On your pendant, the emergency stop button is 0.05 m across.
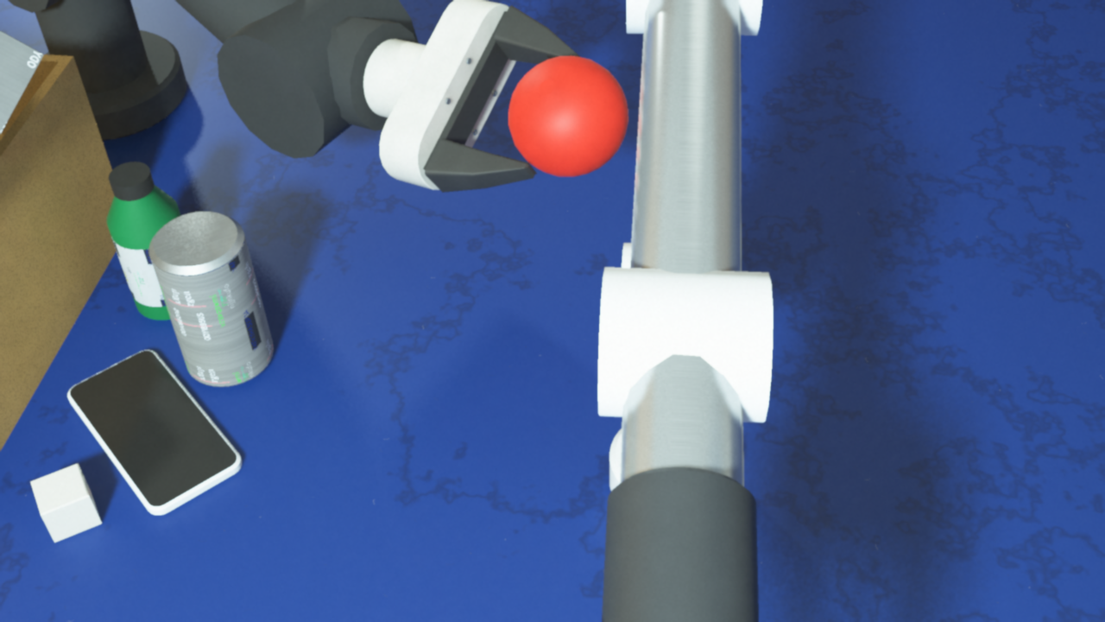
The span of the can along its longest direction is 0.13 m.
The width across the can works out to 0.06 m.
